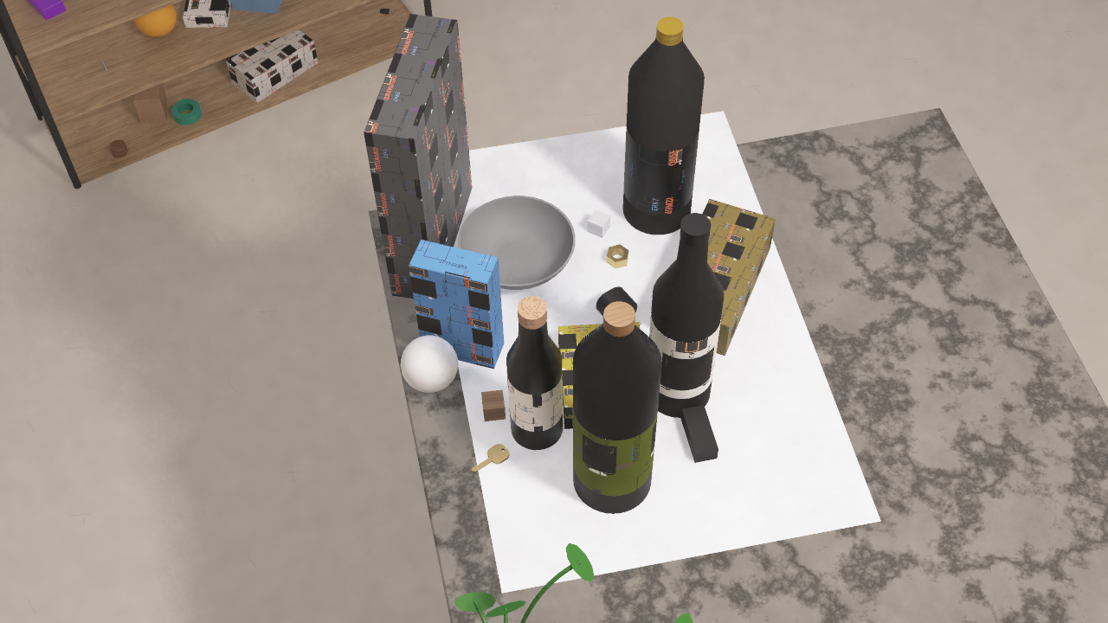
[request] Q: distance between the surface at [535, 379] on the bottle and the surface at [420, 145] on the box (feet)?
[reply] 0.9 feet
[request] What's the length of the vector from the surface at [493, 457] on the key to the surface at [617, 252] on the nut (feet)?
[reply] 1.1 feet
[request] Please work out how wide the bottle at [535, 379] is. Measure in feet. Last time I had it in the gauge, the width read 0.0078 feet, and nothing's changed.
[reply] Roughly 0.2 feet. The 0.0078 feet figure must have the wrong number or unit.
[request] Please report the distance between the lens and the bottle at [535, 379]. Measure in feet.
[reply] 4.8 feet
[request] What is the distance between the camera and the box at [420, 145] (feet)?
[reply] 4.9 feet
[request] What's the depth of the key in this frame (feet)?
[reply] 5.2 feet
